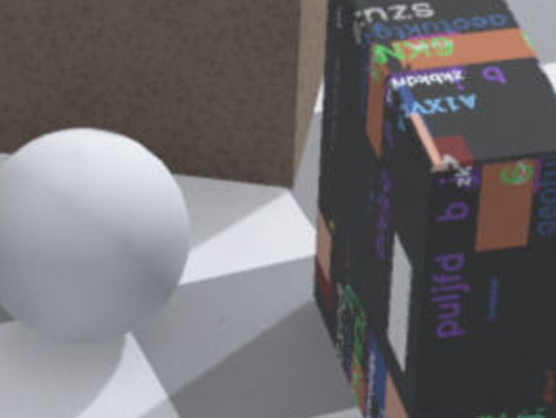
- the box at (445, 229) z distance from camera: 21 inches
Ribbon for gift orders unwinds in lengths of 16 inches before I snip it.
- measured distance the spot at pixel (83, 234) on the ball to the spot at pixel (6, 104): 3 inches
